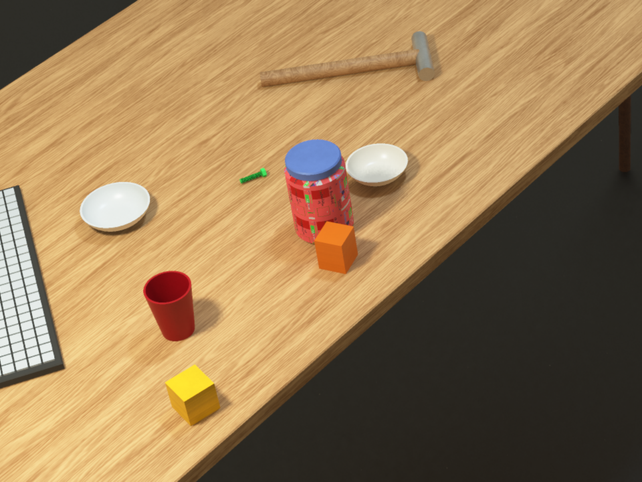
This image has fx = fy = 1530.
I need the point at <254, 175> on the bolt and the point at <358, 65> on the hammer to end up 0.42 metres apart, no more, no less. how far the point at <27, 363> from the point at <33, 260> 0.22 metres
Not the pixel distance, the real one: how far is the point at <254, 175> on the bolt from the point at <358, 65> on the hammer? 0.31 metres
